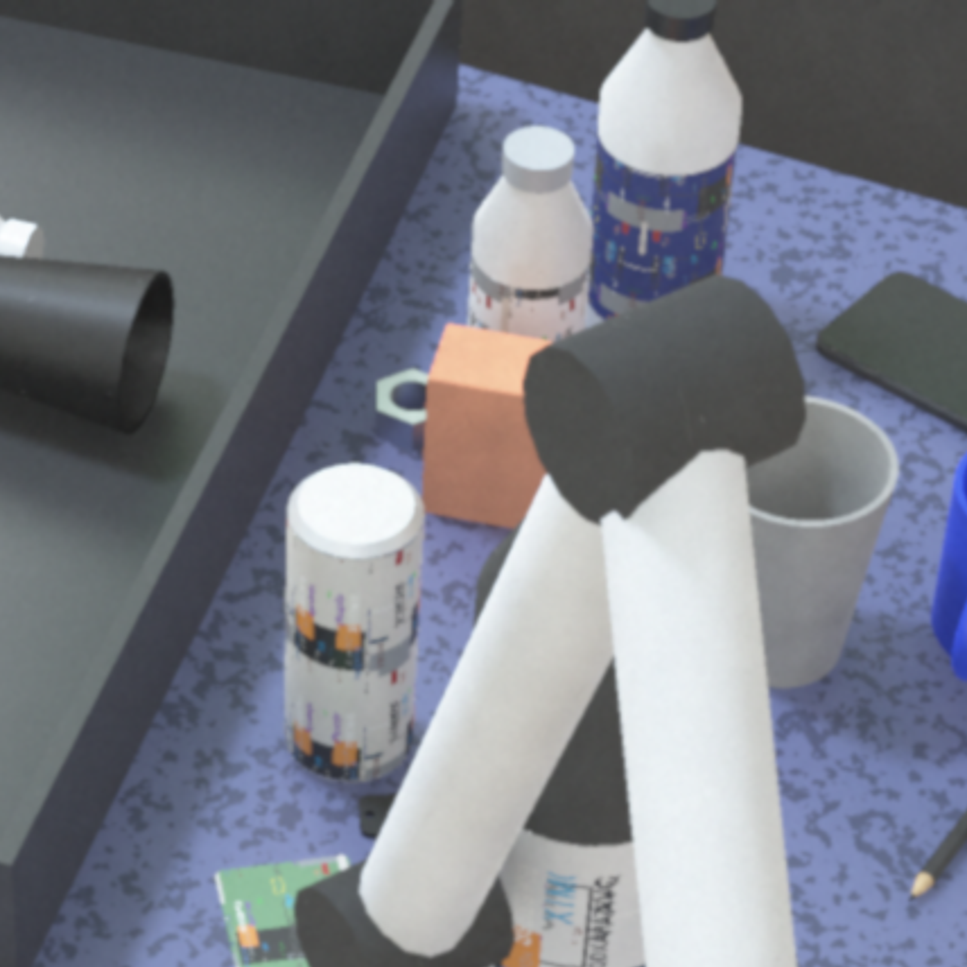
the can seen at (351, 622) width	0.05 m
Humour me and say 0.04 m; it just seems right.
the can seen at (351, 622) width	0.05 m
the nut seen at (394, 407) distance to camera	1.74 m
